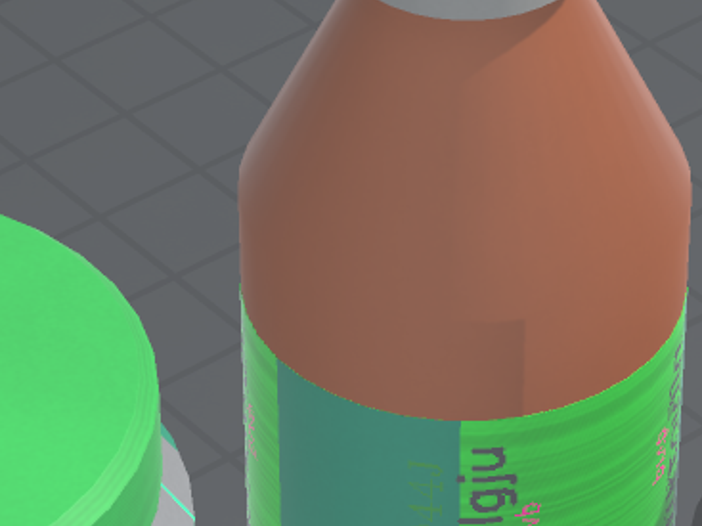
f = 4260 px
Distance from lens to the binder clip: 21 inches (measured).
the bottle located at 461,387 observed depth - 20.2 inches
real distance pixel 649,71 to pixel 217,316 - 3.9 inches
